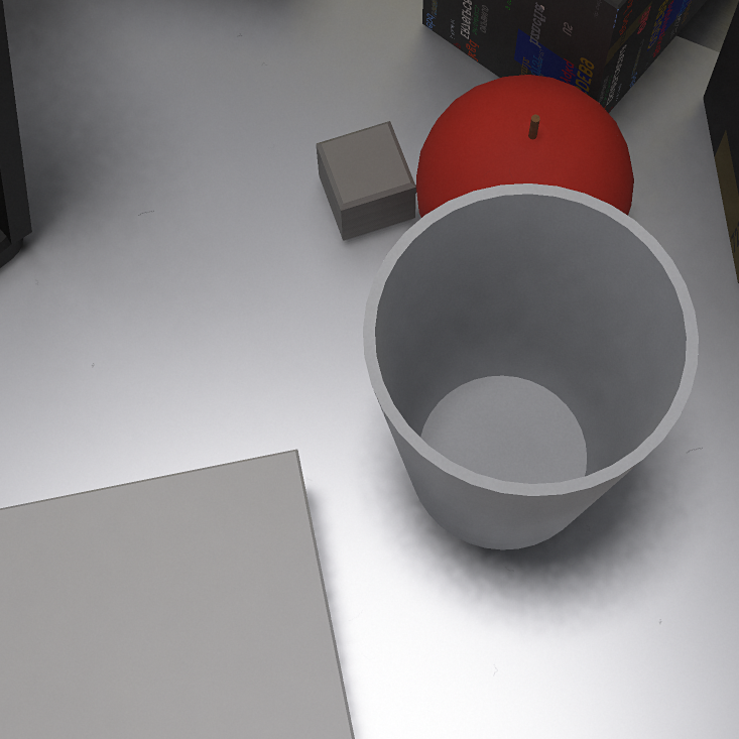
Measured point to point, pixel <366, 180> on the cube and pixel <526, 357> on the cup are 75 millimetres apart.
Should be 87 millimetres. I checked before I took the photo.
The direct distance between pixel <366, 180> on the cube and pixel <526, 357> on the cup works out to 87 millimetres.
